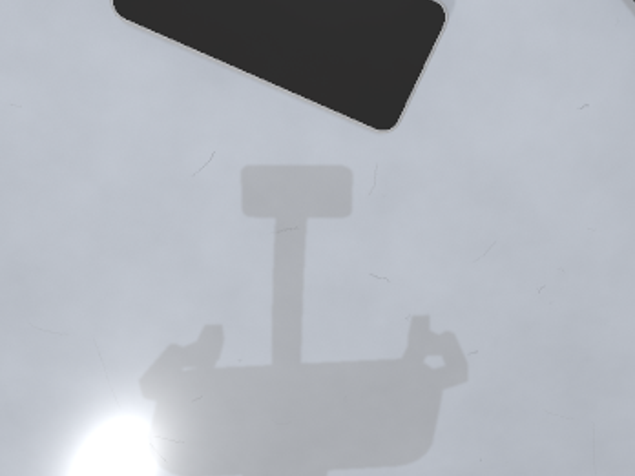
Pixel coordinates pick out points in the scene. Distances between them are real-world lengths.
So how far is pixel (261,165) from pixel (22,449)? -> Going straight from pixel (261,165) to pixel (22,449) covers 24.3 centimeters.
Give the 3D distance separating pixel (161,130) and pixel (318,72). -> Going straight from pixel (161,130) to pixel (318,72) covers 9 centimeters.
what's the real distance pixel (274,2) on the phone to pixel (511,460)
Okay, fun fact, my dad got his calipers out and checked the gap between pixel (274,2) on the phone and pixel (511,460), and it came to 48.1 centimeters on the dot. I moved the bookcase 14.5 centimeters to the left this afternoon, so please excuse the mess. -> Going straight from pixel (274,2) on the phone to pixel (511,460) covers 48.1 centimeters.
